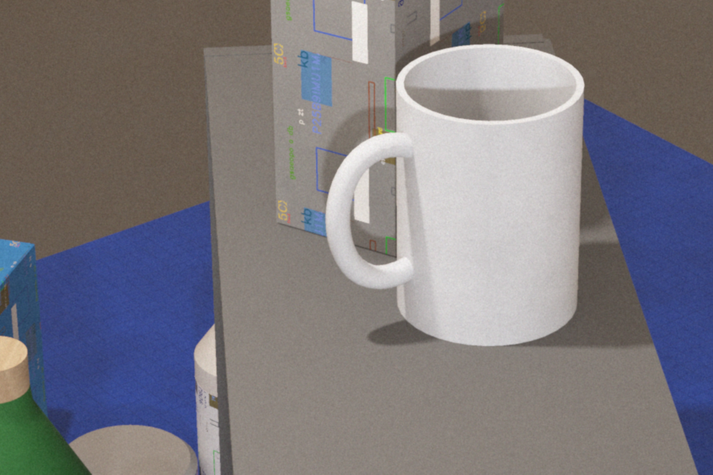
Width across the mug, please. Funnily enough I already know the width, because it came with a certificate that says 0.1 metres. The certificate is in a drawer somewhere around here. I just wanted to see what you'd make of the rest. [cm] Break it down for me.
Actual size ≈ 10.0 cm (as stated)
So the width is 10.0 cm.
